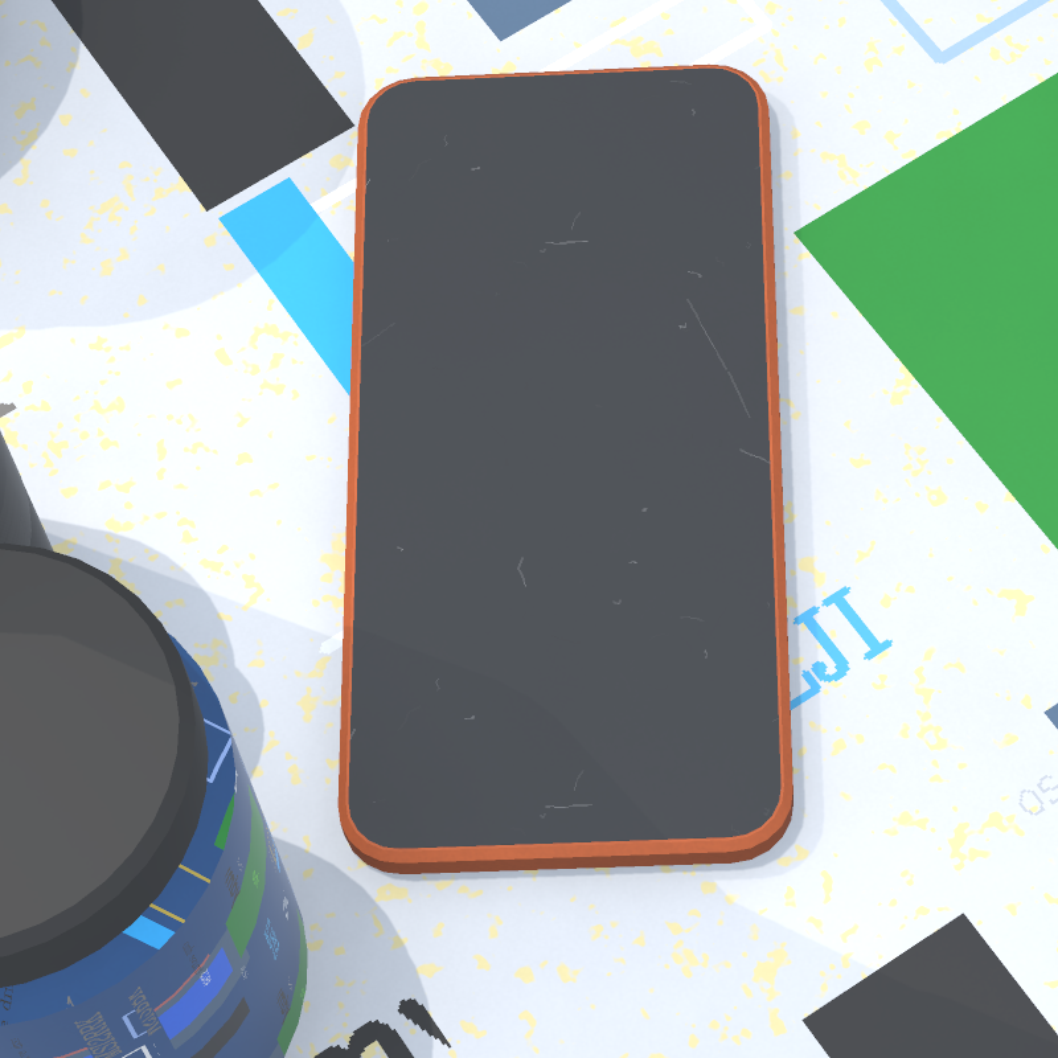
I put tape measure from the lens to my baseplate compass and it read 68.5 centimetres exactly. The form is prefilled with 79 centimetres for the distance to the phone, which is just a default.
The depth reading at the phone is 62.3 centimetres.
